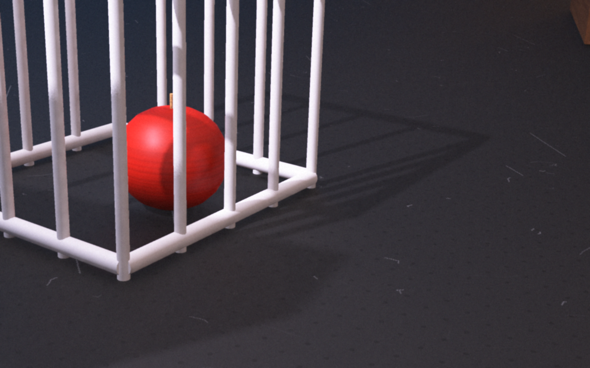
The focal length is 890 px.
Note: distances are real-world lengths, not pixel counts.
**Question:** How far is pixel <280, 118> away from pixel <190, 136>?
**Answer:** 0.066 metres

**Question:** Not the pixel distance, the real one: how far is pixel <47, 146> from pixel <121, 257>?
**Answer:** 0.231 metres

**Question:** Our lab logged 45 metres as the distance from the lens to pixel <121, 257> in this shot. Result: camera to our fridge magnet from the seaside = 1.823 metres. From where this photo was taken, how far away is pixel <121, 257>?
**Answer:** About 0.514 metres, going by the photo. Is 45 metres a typo?

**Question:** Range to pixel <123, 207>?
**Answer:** 0.503 metres

